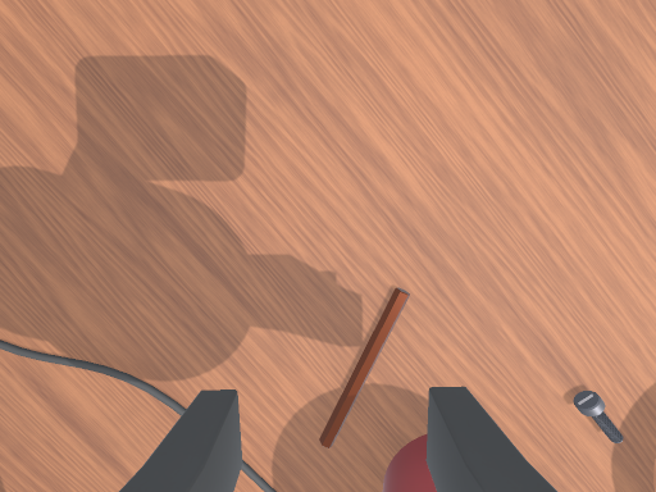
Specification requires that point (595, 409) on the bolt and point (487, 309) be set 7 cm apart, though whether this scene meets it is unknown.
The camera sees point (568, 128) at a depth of 12 cm.
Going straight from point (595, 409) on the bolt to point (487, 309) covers 5 cm.
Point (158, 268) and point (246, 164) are 6 cm apart.
